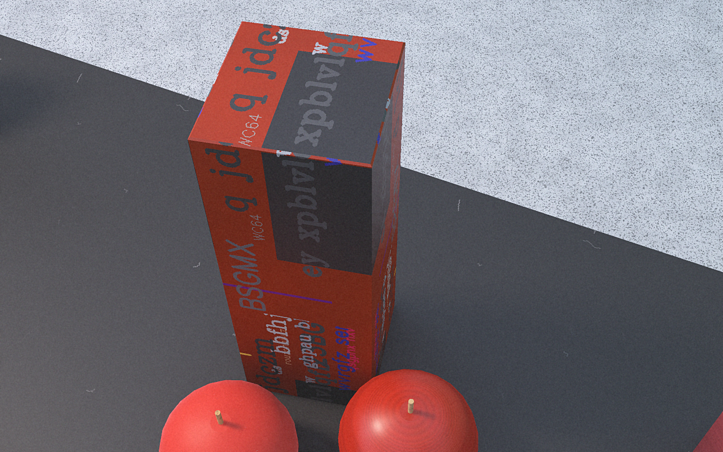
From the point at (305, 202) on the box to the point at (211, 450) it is 134mm.
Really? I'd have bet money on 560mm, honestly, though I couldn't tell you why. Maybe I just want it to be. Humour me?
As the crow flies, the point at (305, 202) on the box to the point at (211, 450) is 134mm.
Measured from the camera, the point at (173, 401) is 470mm away.
